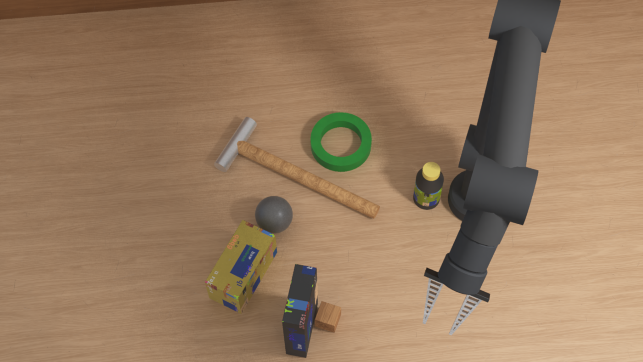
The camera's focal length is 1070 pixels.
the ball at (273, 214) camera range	1.85m
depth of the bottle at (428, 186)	1.85m
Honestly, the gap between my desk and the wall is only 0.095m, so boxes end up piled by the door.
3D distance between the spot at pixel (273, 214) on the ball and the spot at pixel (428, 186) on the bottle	0.27m
